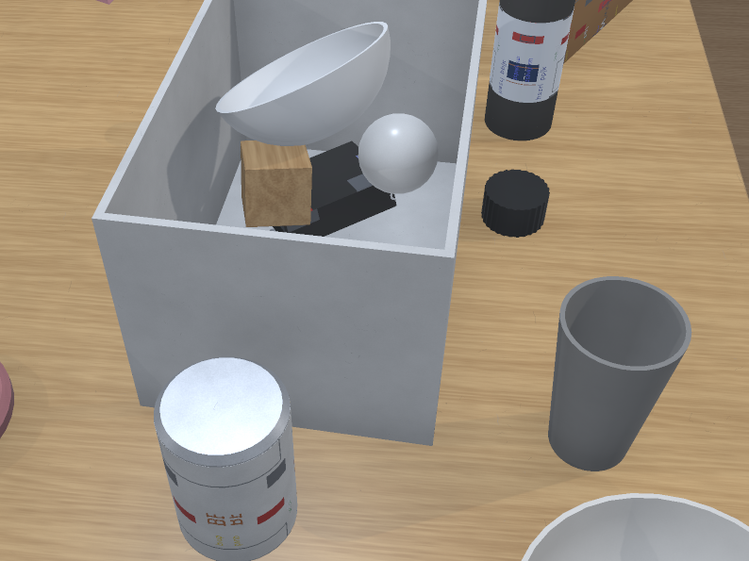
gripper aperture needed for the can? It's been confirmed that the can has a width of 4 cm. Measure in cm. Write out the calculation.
Actual span = 4.0 cm (from the question)
There's nothing to calculate: the width is 4.0 cm.
